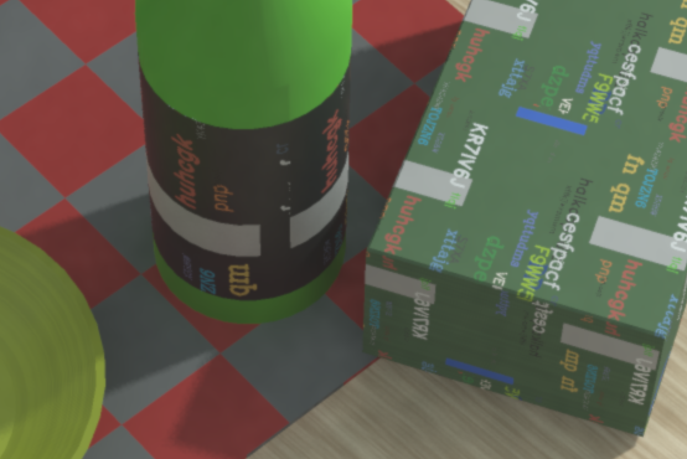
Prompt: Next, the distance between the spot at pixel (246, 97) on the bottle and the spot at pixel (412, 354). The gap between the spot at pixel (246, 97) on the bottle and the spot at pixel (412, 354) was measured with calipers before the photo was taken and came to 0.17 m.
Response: 0.17 m

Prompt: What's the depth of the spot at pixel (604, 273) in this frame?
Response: 1.06 m

